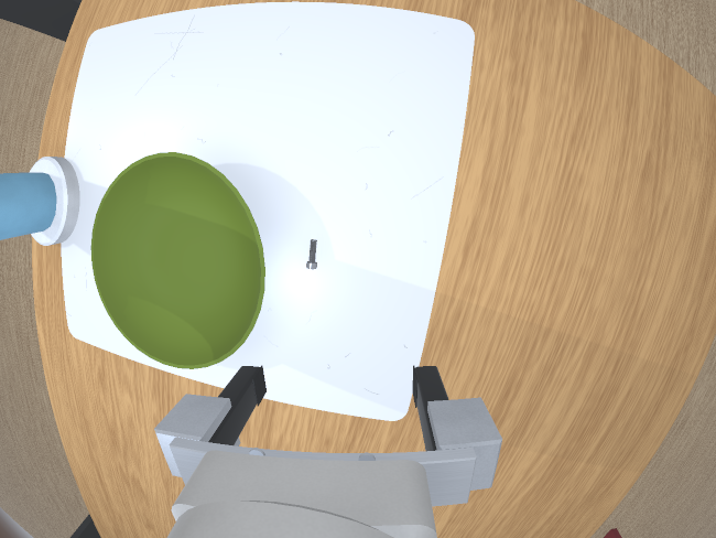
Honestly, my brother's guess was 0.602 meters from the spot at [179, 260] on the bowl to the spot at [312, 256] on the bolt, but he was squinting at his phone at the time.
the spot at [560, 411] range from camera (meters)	0.263
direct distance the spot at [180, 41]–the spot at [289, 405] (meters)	0.327
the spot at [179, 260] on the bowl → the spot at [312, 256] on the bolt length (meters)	0.113
